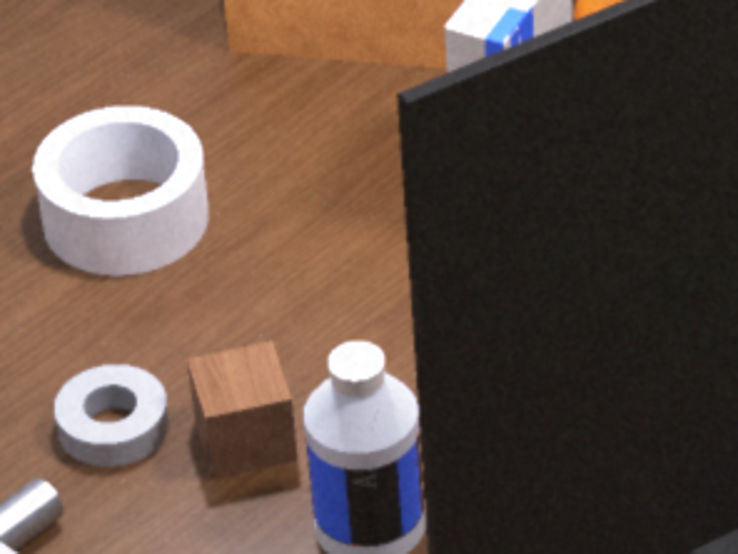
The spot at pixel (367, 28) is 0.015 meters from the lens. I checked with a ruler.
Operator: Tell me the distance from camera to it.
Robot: I think there's been a mix-up: it looks like 2.3 meters, not 0.015 meters.
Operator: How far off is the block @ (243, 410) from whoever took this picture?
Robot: That's 2.02 meters.
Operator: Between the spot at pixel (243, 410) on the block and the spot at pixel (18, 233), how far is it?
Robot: ~0.27 meters
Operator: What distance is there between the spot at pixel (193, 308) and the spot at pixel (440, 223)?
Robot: I'd say 0.57 meters.
